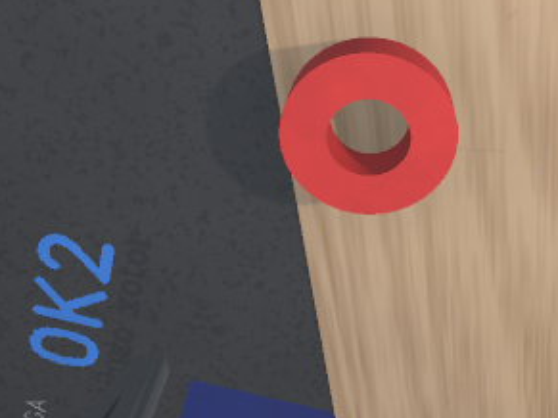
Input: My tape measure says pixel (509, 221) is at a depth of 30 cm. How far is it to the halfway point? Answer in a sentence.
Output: That comes to 15 cm.
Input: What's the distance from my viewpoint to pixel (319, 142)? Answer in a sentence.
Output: The scene depth at pixel (319, 142) is 27 cm.
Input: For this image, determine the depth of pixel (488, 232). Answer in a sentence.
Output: Measured from the camera, pixel (488, 232) is 30.5 cm away.
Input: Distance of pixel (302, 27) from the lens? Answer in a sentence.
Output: The camera is separated from pixel (302, 27) by 26.5 cm.
